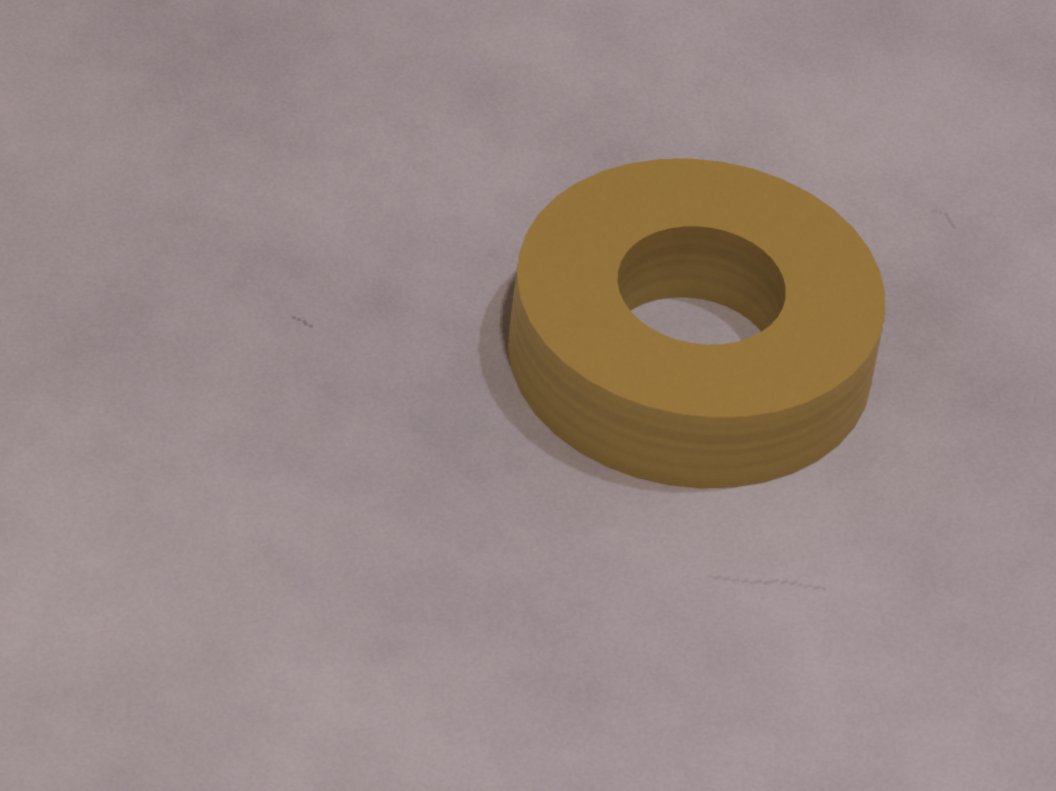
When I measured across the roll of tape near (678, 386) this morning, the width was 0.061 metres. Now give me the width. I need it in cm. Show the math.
Actual size = 6.1 cm (your figure)
No estimate is needed, so the answer is 6.1 cm.
